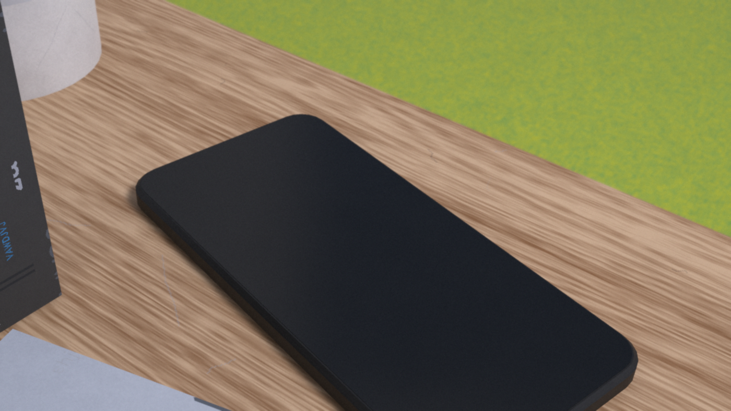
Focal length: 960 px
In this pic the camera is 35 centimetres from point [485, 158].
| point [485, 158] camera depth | 35 centimetres. |
